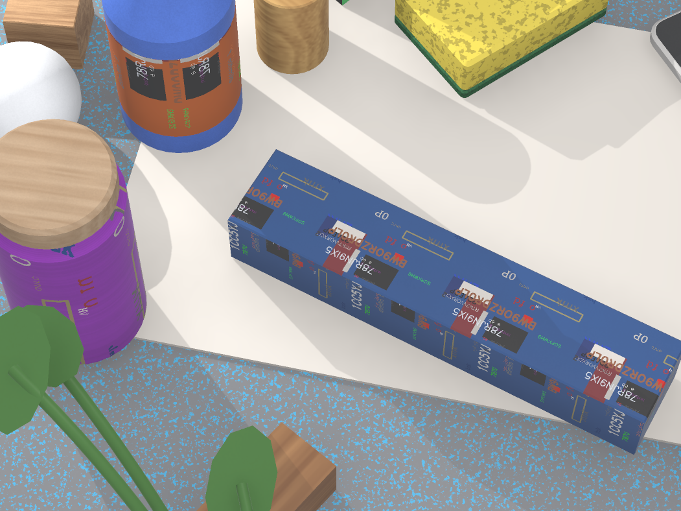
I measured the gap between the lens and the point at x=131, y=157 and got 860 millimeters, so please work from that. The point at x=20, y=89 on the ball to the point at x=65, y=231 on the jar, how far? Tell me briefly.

129 millimeters

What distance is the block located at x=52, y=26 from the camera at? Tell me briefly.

The depth is 856 millimeters.

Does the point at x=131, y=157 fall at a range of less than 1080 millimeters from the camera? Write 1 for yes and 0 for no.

1

